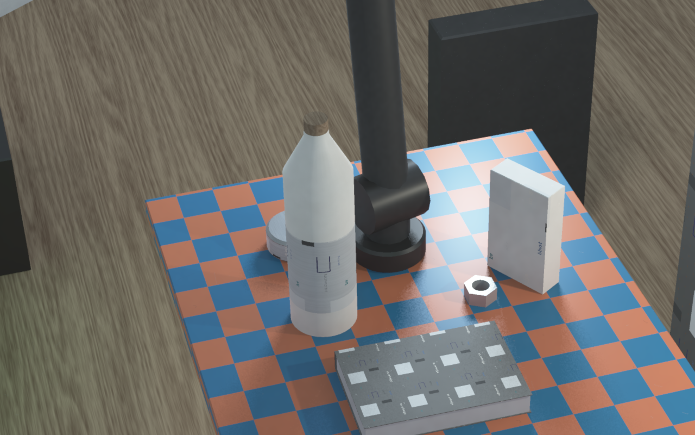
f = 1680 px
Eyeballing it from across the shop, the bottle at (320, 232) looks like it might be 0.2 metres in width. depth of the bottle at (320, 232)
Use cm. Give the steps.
Physical span ≈ 8.7 cm
Opposite edges: (285, 225), (355, 222)
Span in the image = √((355 − 285)² + (225 − 222)²) = 70 px
Distance from the camera = focal length × physical span / span in the image = 1680 × 8.7 / 70 = 208.8 cm
